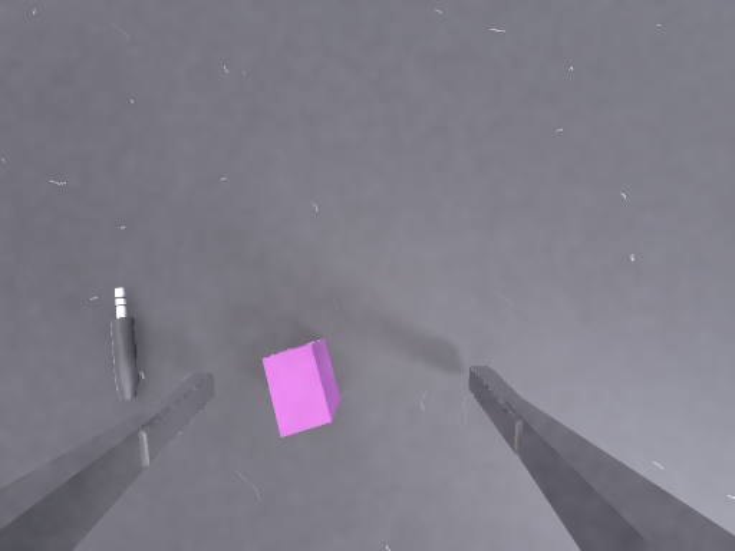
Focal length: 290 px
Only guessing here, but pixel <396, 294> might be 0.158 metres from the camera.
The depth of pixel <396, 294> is 0.13 metres.
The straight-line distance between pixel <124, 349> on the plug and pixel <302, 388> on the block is 0.084 metres.
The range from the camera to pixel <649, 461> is 0.118 metres.
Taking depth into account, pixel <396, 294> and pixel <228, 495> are 0.109 metres apart.
